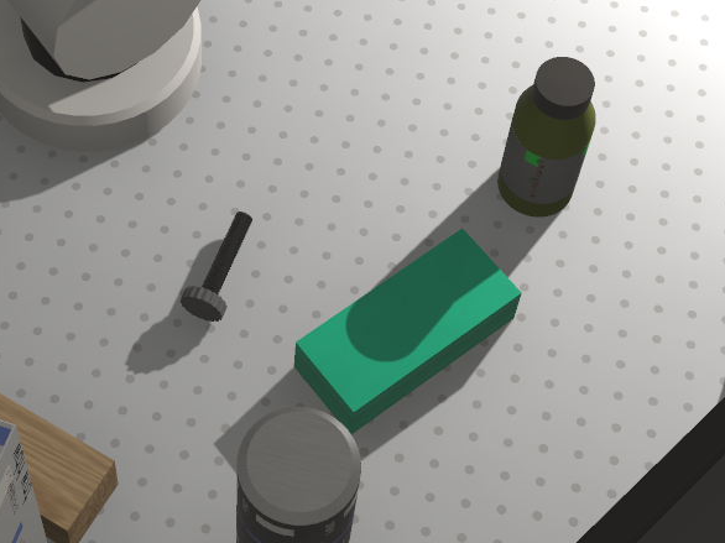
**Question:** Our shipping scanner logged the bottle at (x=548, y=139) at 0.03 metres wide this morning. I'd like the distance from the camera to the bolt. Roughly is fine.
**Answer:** 0.69 metres

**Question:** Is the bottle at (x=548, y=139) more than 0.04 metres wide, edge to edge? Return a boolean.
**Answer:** False

